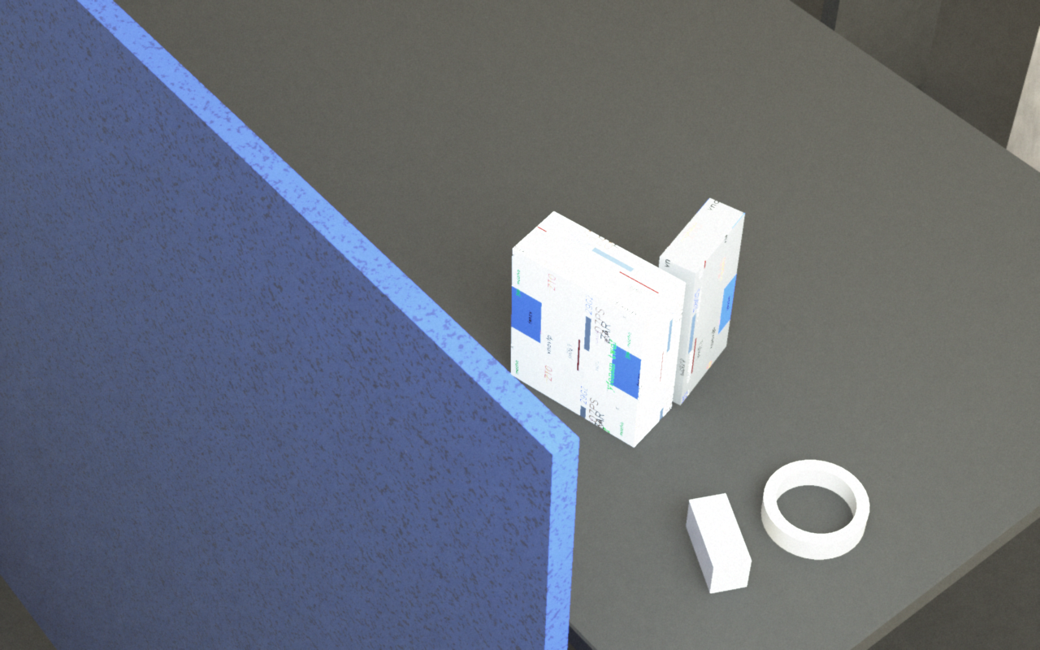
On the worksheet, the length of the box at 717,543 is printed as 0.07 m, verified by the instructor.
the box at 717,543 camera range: 1.35 m
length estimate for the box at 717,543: 0.07 m
